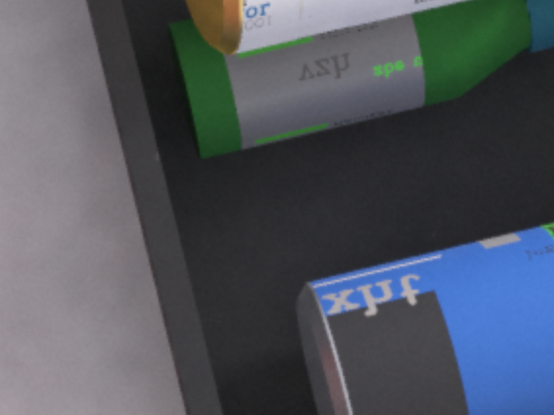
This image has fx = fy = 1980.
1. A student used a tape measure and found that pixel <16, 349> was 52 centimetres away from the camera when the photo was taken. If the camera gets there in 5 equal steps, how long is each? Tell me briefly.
It works out to 10.4 centimetres.
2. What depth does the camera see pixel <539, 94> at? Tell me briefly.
53.5 centimetres.
